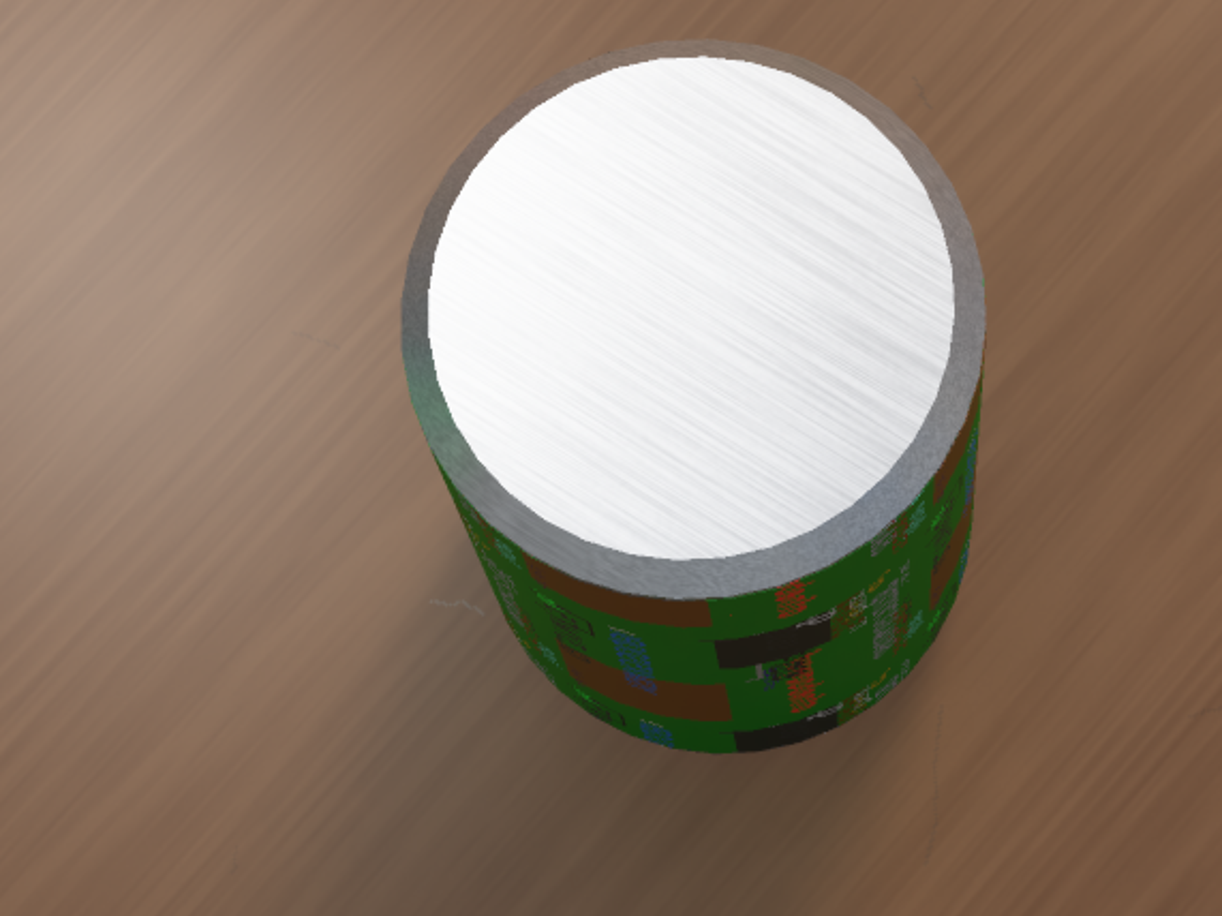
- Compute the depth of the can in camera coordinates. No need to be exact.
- 48 centimeters
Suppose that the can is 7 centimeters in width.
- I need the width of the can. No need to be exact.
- 7 centimeters
